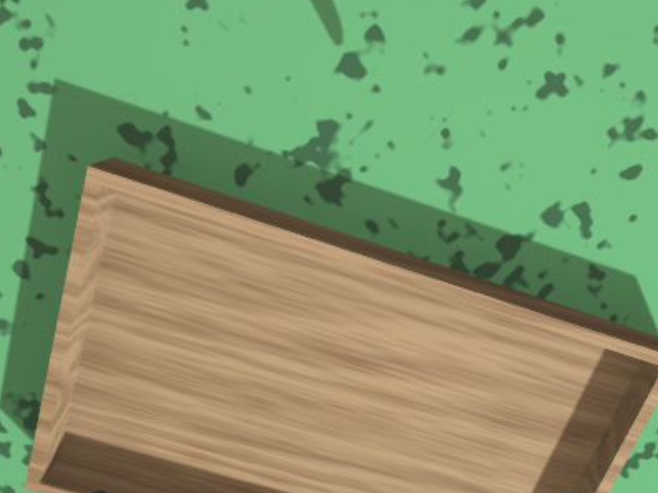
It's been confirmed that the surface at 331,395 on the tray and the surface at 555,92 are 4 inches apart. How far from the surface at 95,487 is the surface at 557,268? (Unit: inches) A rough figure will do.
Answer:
Straight line: 6 inches.
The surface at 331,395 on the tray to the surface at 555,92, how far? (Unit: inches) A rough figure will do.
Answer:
I'll go with the given 4 inches.
